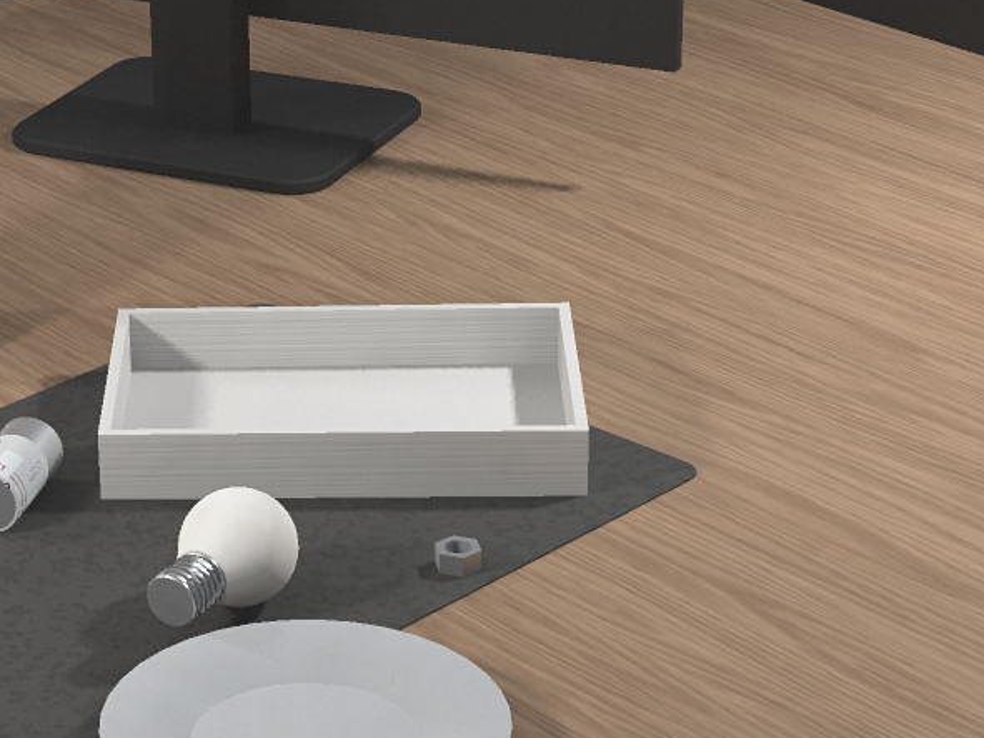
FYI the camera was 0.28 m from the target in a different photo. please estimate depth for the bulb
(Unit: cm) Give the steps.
True span: about 5.1 cm
Endpoints: (178, 538), (277, 592)
Span in the image = sqrt((277 - 178)^2 + (592 - 538)^2) = 113 px
Focal length: about 3180 px
Distance from the camera = focal length * true span / span in the image = 3180 * 5.1 / 113 = 143.5 cm
